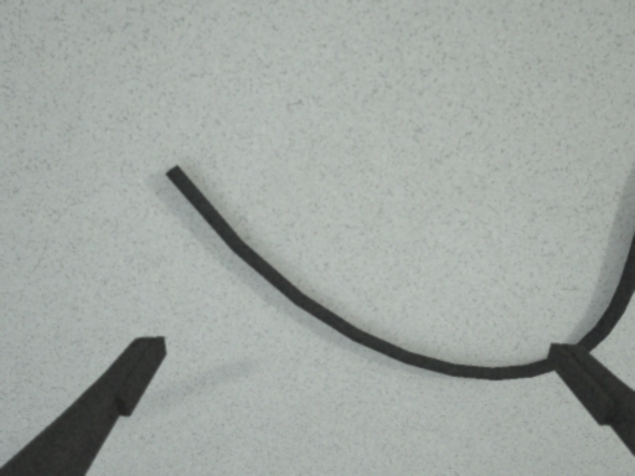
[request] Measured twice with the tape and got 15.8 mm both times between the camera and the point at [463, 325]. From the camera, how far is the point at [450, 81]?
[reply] 12.8 cm.
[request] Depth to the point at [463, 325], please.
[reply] About 15.8 cm, going by the photo. Is 15.8 mm a typo?
